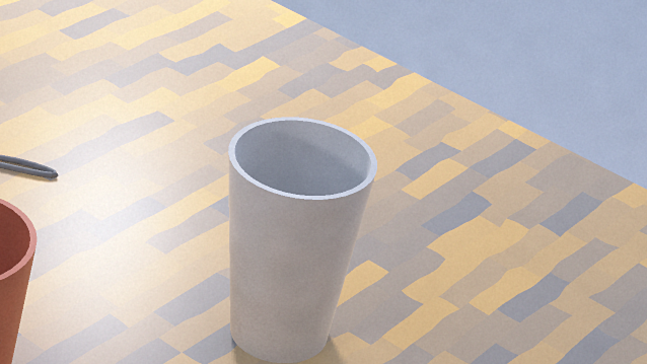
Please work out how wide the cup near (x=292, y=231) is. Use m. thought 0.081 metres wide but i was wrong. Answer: 0.062 metres
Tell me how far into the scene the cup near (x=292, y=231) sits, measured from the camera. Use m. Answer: 0.799 metres
